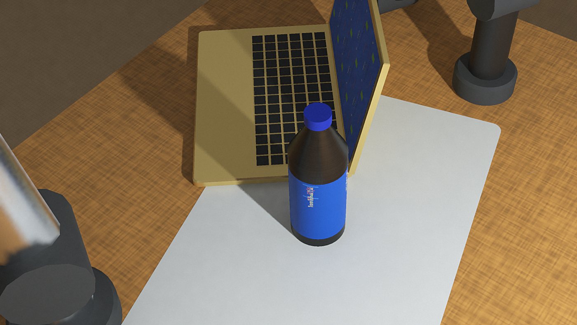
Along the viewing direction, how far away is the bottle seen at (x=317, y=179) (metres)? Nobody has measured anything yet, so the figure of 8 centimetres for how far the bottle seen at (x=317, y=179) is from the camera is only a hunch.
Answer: approx. 0.856 m
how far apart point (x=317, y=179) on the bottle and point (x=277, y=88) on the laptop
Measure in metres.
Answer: approx. 0.295 m
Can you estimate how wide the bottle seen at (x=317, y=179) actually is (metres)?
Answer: approx. 0.066 m
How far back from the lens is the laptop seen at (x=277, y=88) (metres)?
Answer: approx. 1.119 m
